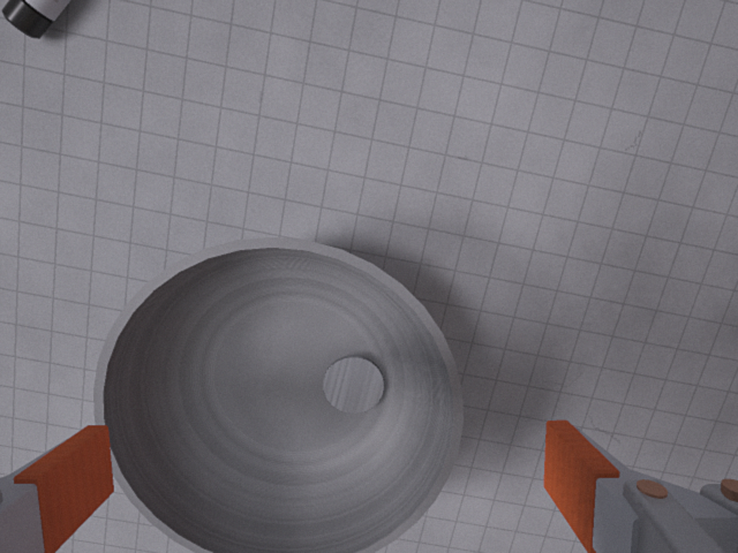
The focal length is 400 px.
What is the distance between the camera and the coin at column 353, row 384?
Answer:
The coin at column 353, row 384 sits about 0.152 m away.
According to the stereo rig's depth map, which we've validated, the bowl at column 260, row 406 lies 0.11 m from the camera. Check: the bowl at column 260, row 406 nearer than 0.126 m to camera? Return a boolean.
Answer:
true
